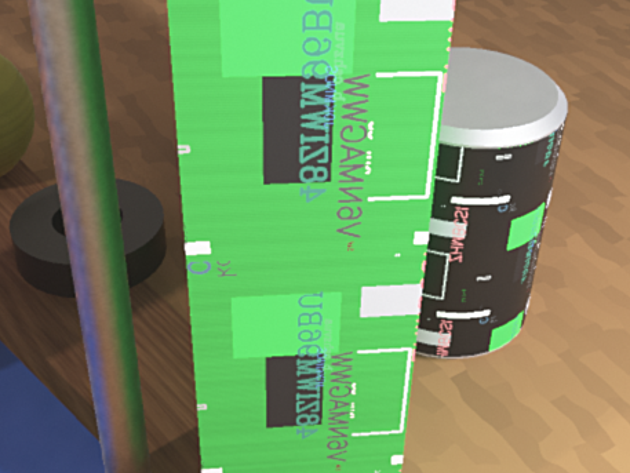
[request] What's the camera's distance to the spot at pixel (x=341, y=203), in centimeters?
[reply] It's about 23.5 cm away.
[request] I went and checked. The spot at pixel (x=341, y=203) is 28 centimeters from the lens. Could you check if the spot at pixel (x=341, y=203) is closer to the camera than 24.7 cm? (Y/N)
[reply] N
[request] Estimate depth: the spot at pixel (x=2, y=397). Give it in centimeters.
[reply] The depth is 44.8 cm.
